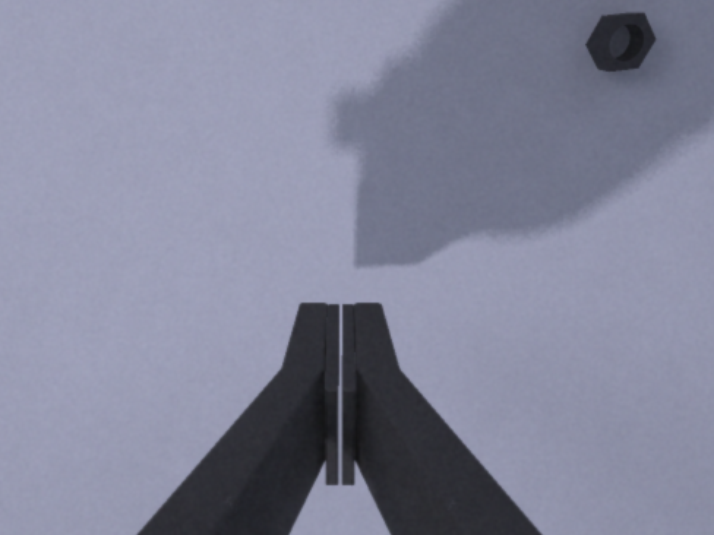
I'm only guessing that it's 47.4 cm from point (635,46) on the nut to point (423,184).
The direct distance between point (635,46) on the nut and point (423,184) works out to 6.2 cm.
